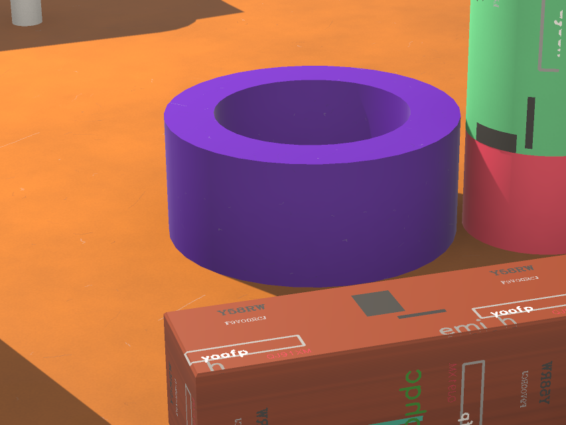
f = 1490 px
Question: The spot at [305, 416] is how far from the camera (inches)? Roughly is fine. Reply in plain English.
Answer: The depth of the spot at [305, 416] is 17 inches.

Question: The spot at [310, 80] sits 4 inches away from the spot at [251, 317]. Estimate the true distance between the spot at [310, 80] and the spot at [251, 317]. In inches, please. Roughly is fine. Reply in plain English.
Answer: A string stretched from the spot at [310, 80] to the spot at [251, 317] would measure 4 inches.

